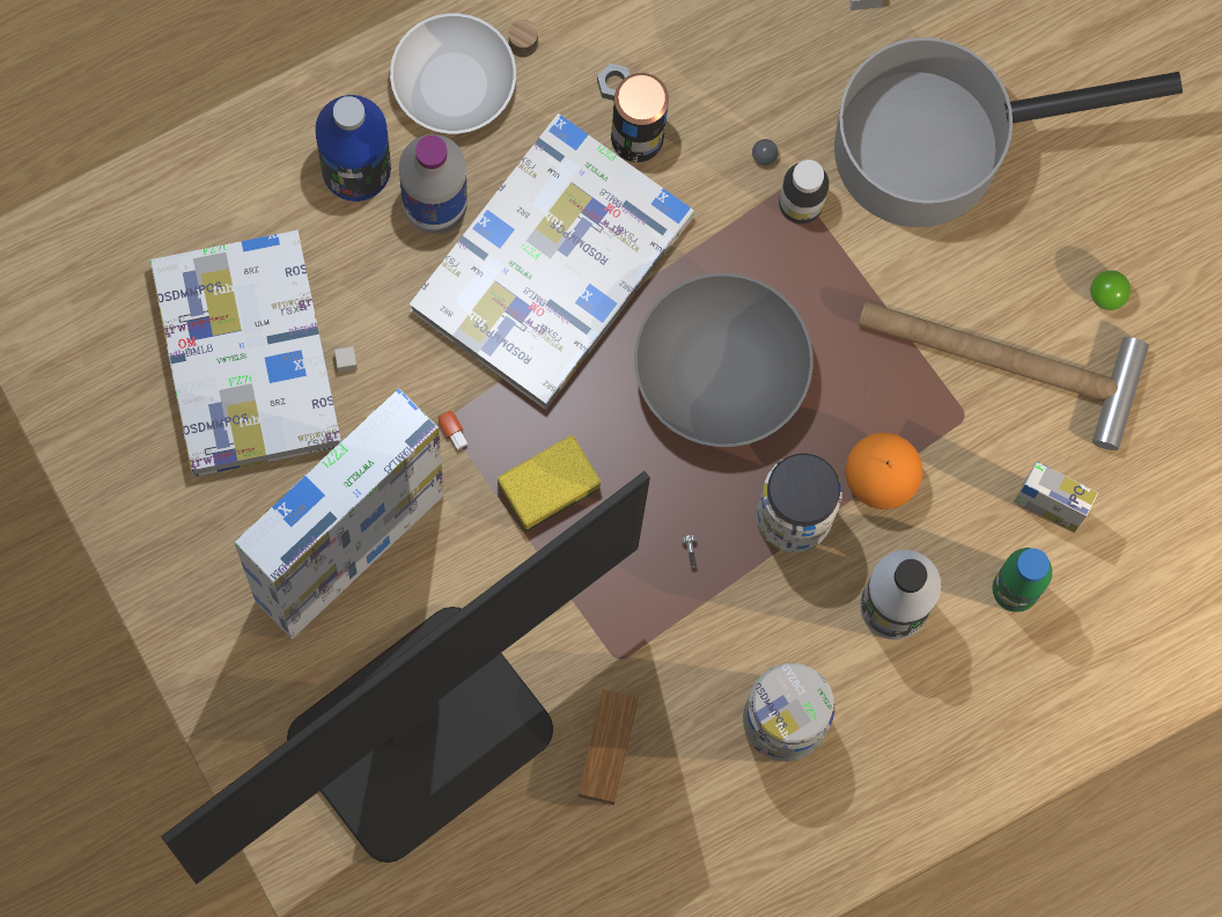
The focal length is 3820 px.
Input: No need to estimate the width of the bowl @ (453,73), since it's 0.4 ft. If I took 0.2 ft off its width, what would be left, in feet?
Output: 0.2
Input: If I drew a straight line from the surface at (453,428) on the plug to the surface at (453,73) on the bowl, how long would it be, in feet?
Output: 1.2
